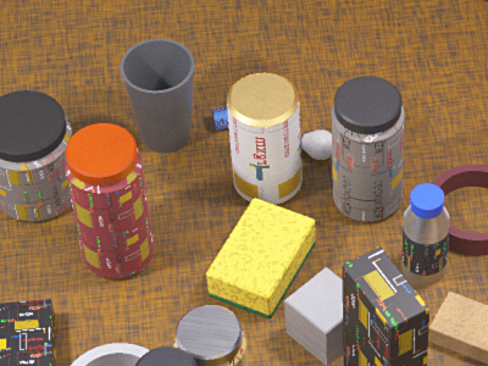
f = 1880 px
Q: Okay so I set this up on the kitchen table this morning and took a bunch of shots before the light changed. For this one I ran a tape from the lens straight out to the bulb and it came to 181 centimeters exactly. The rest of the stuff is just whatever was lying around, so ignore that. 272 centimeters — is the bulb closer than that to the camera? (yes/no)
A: Yes
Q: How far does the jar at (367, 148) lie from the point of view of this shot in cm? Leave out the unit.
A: 169
